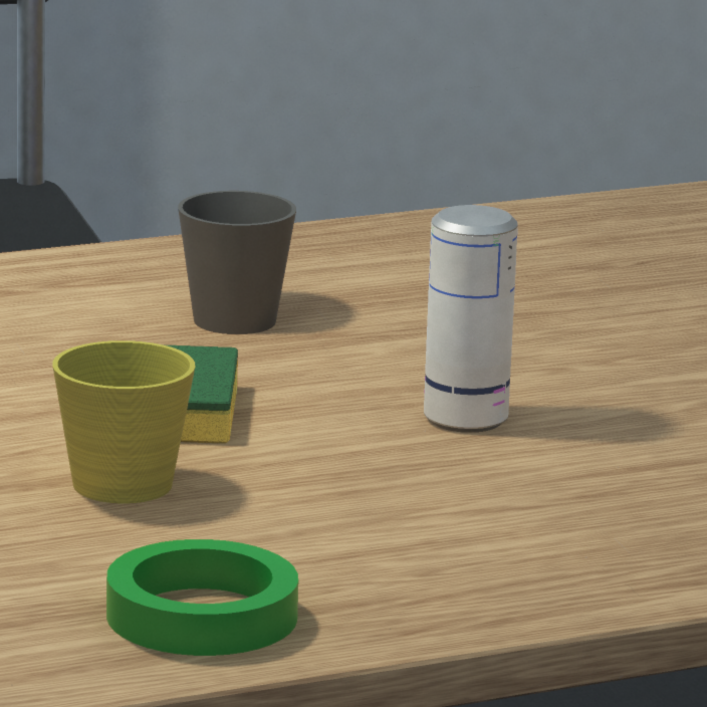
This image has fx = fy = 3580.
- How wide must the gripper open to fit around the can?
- 0.05 m
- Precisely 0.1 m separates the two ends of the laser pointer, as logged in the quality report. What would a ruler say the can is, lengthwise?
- 0.14 m
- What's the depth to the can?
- 2.19 m
